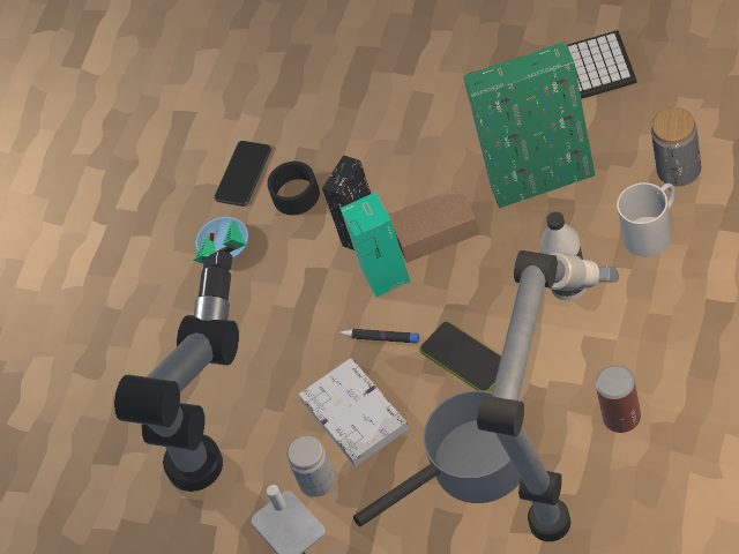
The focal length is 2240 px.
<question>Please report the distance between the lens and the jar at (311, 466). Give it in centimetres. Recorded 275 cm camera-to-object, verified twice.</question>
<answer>It's 275 cm, as stated.</answer>
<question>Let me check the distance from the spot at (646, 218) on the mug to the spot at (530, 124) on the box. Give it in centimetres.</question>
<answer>21 cm</answer>
